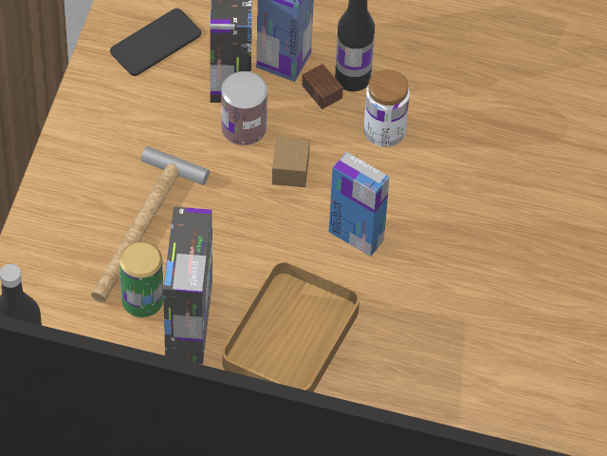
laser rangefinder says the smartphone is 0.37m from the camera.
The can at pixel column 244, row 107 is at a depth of 4.6m.
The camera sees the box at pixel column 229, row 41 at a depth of 4.6m.
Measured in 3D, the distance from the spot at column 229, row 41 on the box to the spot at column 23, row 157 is 1m.
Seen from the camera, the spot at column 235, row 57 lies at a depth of 4.6m.
